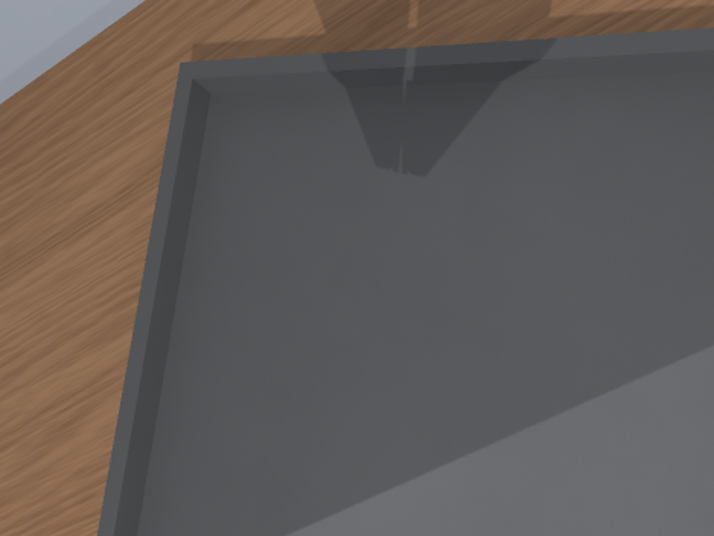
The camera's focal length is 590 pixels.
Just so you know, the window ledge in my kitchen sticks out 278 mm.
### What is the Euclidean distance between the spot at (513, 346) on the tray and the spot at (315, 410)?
70 mm.

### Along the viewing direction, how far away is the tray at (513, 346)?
181 mm.

